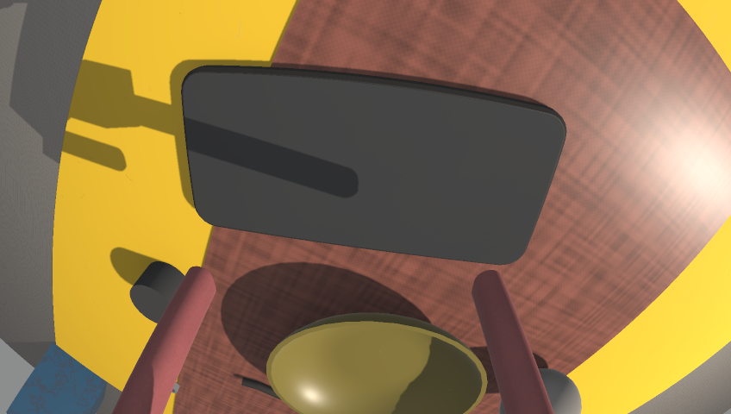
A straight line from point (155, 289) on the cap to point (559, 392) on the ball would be 25 cm long.
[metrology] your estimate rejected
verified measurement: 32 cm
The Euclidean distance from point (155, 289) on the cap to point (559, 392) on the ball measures 32 cm.
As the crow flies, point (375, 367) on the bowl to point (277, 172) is 19 cm.
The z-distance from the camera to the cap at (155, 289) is 24 cm.
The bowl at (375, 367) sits 29 cm from the camera.
